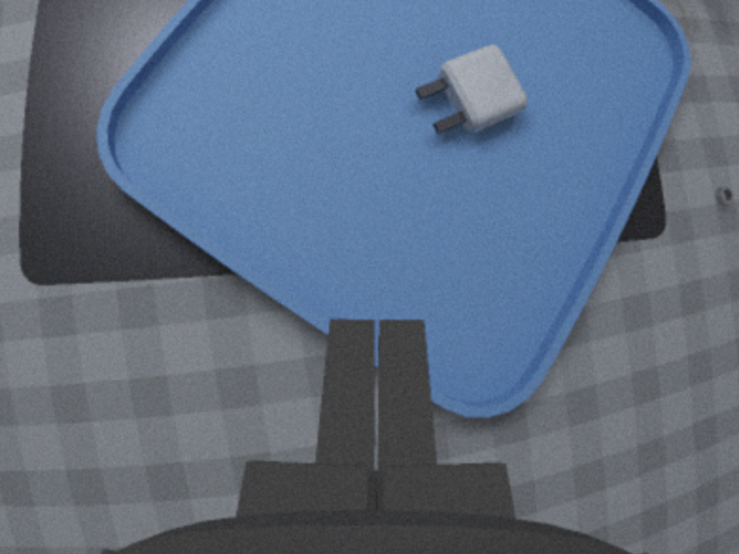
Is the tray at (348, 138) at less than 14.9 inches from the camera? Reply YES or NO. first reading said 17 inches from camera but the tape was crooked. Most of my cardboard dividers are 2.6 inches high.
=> YES
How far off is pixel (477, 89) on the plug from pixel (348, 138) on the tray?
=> roughly 3 inches
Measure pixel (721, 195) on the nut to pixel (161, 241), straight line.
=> roughly 14.2 inches
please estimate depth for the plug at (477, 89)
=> roughly 11.5 inches
